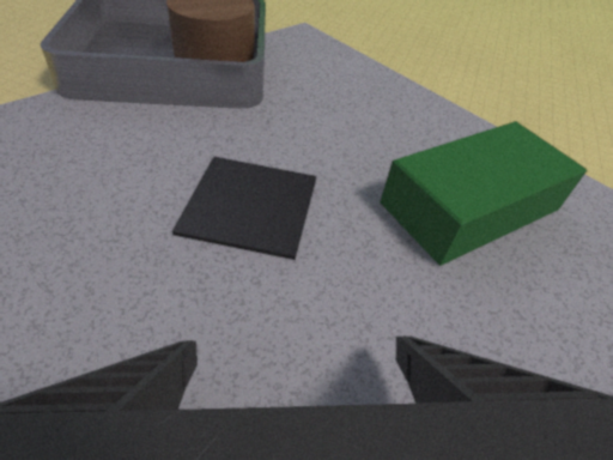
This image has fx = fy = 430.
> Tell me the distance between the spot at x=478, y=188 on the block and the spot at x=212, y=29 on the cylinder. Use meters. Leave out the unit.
0.176
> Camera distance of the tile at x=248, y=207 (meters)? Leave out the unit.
0.2
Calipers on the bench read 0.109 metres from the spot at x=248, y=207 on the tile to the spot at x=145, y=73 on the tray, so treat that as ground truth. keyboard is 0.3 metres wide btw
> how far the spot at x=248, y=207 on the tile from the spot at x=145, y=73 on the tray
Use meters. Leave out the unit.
0.109
